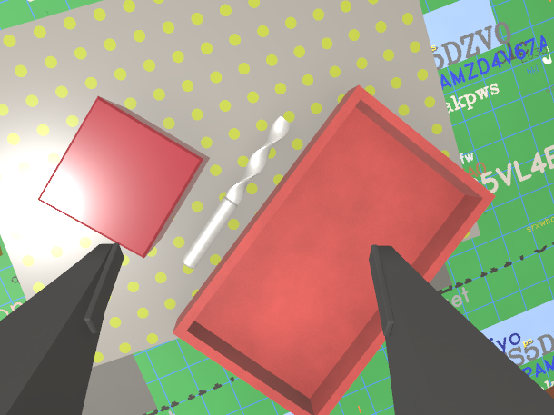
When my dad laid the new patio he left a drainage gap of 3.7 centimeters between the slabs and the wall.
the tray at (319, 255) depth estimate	28.3 centimeters
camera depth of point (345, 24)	26.9 centimeters
